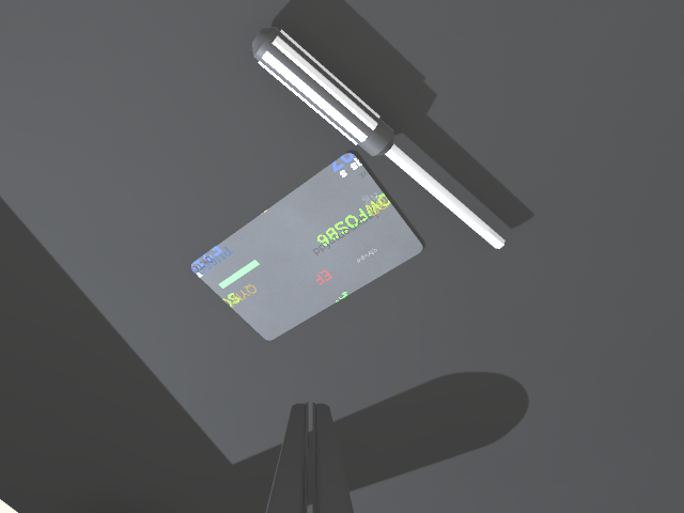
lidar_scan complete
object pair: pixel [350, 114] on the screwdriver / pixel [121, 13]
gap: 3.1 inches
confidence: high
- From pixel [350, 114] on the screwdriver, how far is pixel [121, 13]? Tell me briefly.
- A string stretched from pixel [350, 114] on the screwdriver to pixel [121, 13] would measure 3.1 inches.
